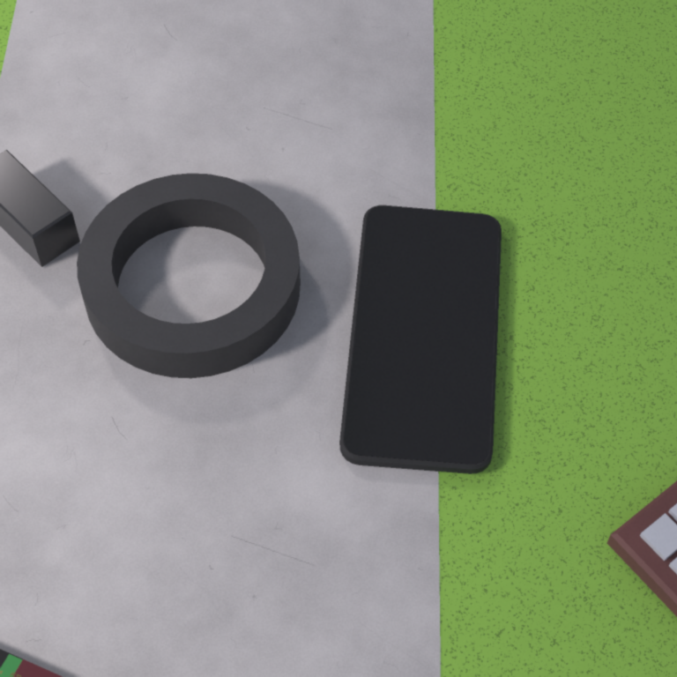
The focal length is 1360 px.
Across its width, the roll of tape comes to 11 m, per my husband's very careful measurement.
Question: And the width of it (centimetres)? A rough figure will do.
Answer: Roughly 11 centimetres. The 11 m figure must have the wrong number or unit.

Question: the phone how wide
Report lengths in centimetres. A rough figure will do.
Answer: ~7 centimetres

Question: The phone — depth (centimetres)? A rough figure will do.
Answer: ~68 centimetres

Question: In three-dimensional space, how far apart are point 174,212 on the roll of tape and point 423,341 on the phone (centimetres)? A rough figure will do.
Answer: ~15 centimetres

